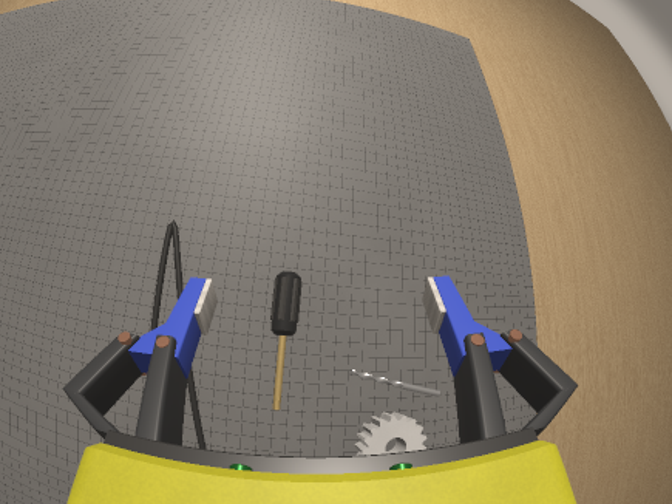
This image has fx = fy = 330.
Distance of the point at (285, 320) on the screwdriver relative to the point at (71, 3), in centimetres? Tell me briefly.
Close to 56.1 cm.

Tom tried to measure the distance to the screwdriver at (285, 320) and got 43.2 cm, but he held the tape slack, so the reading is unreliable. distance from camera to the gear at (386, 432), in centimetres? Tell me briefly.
Looks like 20.7 cm.

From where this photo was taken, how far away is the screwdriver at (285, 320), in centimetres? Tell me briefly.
Its depth is about 21.7 cm.

